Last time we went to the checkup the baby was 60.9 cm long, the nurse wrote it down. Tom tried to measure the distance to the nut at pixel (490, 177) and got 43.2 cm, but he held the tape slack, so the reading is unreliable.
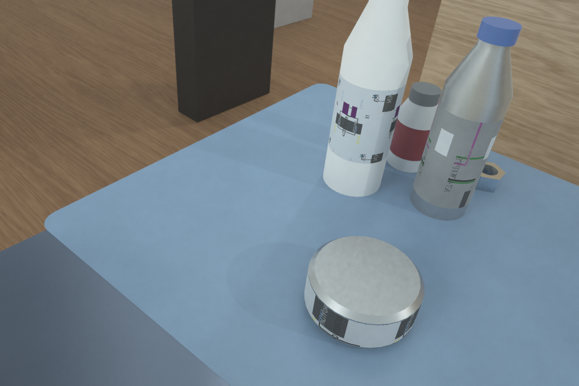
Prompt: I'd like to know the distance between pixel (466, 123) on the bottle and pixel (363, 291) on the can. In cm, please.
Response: 17.1 cm.

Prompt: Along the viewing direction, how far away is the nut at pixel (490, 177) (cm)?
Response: 49.2 cm.

